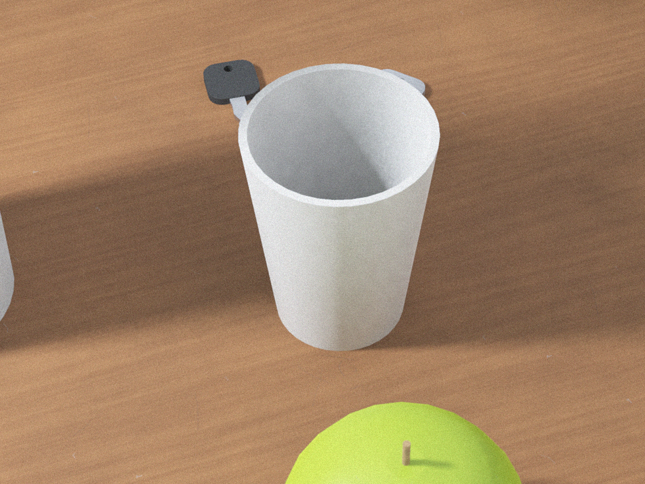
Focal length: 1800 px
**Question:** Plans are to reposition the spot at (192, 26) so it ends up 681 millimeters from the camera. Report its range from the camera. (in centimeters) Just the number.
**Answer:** 81

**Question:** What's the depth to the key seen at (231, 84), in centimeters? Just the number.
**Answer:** 77.9

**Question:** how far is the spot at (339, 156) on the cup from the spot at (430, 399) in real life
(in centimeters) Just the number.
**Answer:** 9.7

